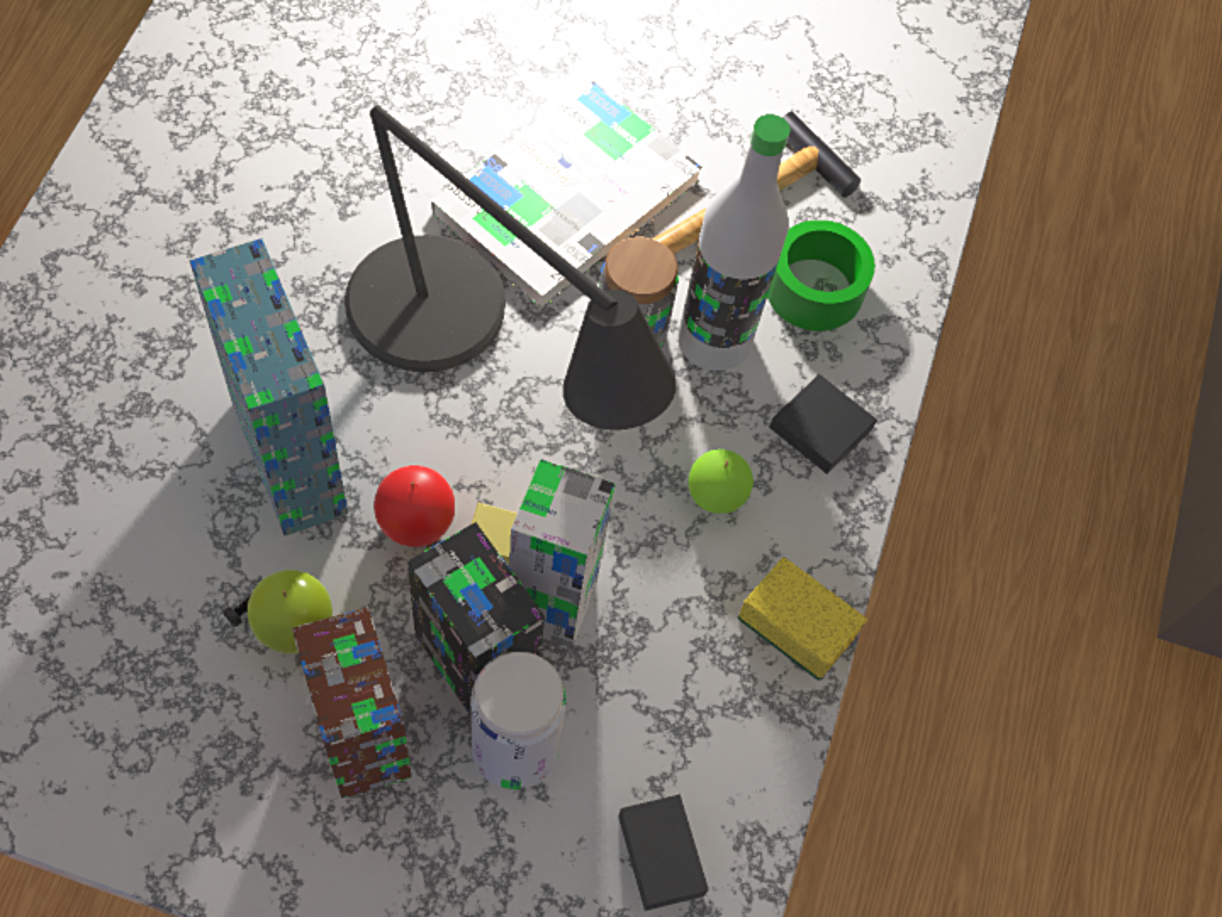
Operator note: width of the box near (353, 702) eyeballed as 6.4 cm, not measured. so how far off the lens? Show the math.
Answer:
Physical span ≈ 6.1 cm
Edges: (317, 713), (392, 691)
Span in pixels = sqrt((392 - 317)^2 + (713 - 691)^2) = 78 px
Focal length ≈ 1400 px
Distance from the camera = focal length * physical span / span in pixels = 1400 * 6.1 / 78 = 109.5 cm
